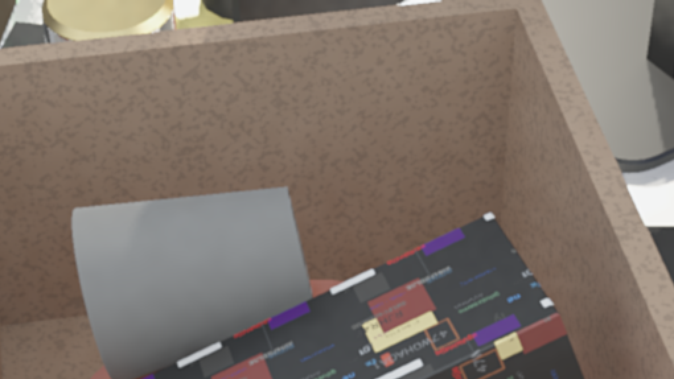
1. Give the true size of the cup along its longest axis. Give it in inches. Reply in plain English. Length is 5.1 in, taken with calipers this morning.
Based on your figure, 5.1 in.
